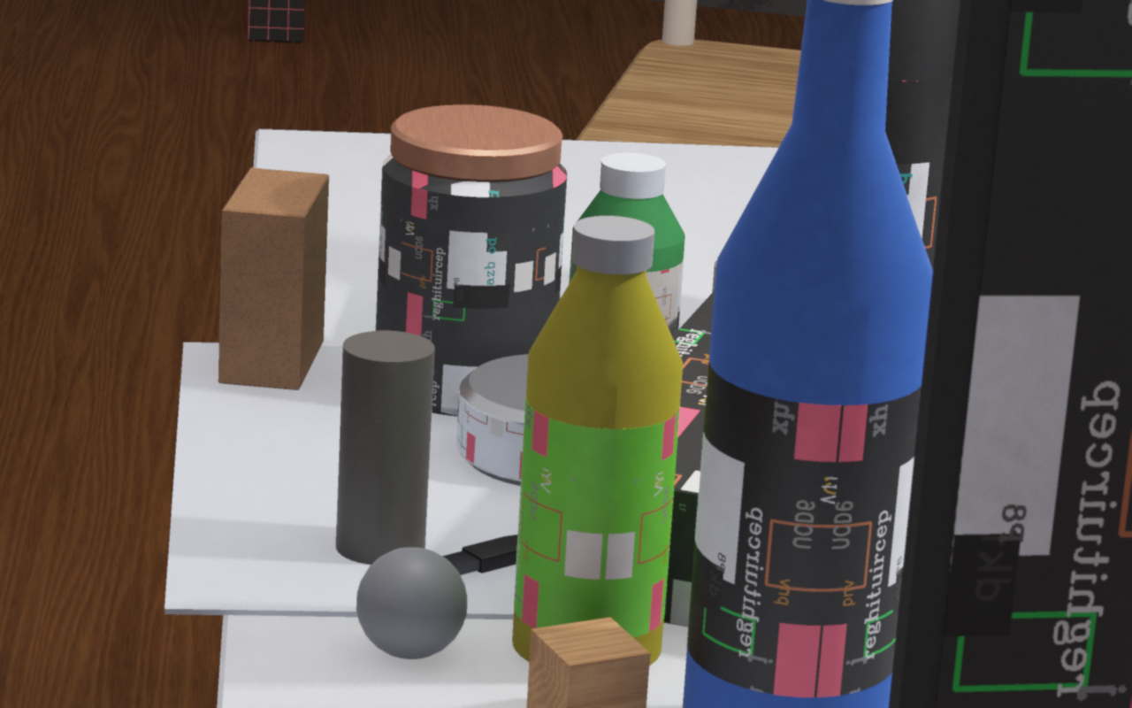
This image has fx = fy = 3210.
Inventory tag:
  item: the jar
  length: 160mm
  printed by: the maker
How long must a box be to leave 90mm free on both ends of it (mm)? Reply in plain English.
That would be 340mm.

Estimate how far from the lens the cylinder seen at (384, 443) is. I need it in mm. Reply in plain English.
The range from the camera to the cylinder seen at (384, 443) is 1612mm.

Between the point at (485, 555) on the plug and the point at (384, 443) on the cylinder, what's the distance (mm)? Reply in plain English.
The 3D distance between the point at (485, 555) on the plug and the point at (384, 443) on the cylinder comes to 79mm.

